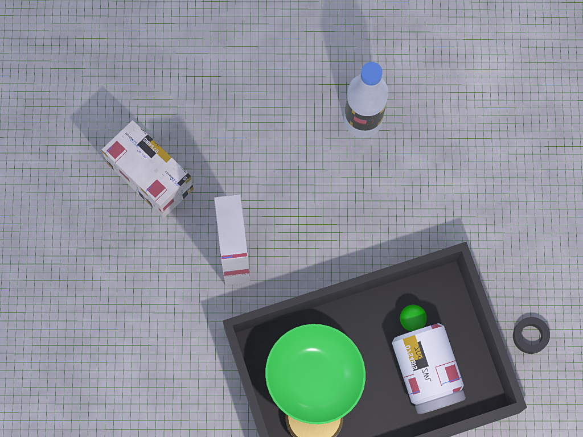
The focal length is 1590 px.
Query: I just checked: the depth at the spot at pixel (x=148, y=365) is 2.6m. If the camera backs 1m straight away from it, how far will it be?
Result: 3.6m
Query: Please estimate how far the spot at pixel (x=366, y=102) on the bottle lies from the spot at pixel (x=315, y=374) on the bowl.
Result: approximately 0.44m
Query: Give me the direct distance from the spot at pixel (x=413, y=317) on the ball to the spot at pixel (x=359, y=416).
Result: approximately 0.19m
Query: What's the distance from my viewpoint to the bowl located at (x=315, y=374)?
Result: approximately 2.55m
